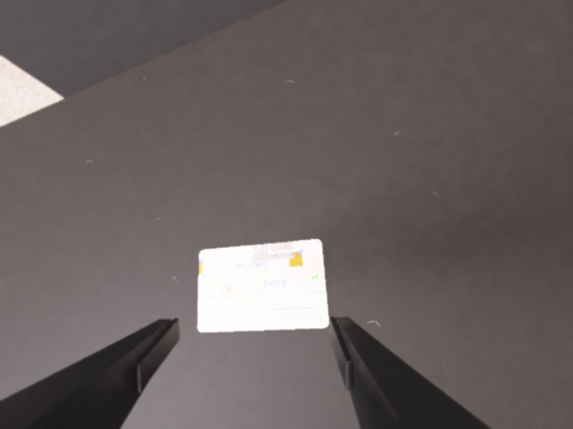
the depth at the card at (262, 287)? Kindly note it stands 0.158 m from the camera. 0.158 m
